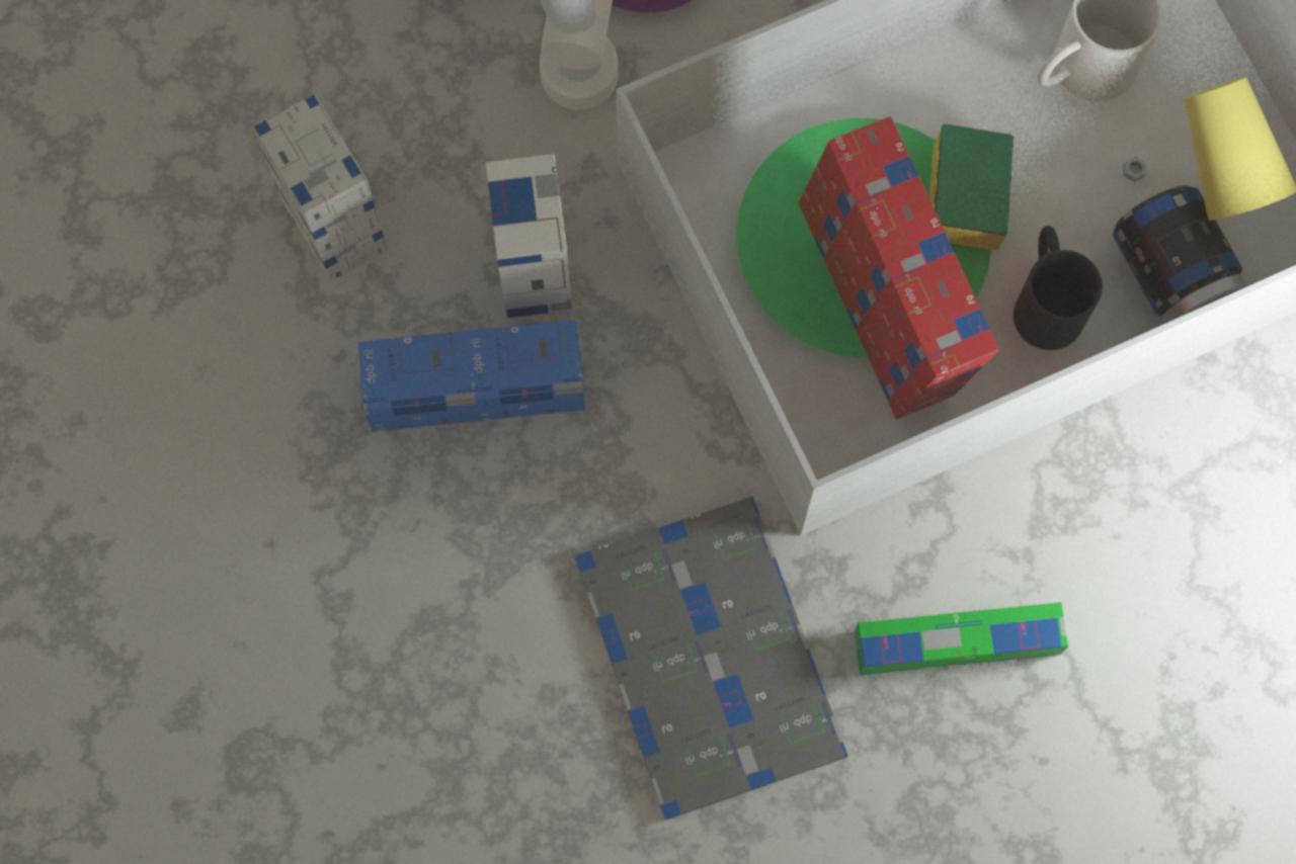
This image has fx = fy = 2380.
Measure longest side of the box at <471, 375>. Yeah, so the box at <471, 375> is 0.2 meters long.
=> 0.2 meters
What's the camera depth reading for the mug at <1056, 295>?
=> 2.26 meters
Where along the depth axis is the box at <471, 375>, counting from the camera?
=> 2.17 meters
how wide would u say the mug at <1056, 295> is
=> 0.07 meters
